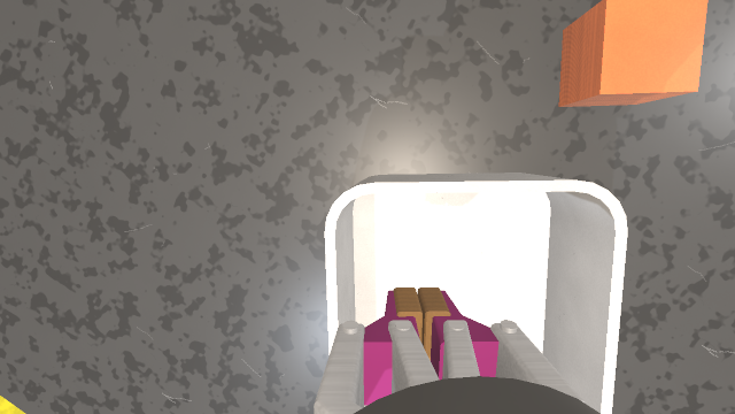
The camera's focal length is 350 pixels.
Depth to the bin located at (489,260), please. 0.194 meters
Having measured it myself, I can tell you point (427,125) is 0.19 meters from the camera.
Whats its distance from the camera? 0.19 meters
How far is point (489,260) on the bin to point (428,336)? 0.096 meters
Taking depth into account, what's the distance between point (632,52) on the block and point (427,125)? 0.091 meters
